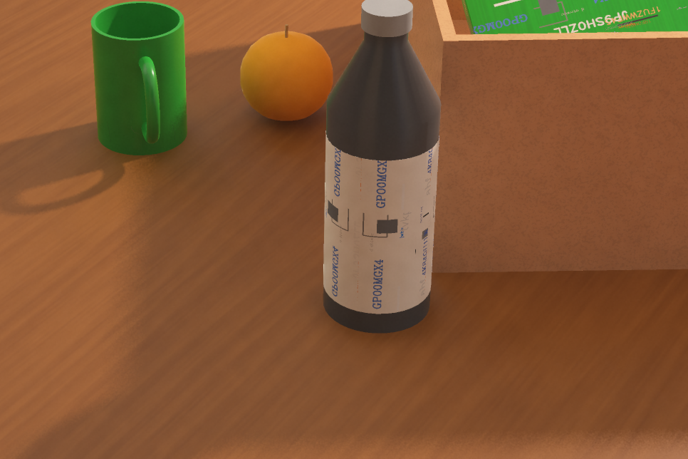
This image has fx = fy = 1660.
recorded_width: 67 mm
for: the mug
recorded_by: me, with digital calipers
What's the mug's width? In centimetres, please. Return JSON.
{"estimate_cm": 6.7}
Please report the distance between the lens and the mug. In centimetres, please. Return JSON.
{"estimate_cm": 121.3}
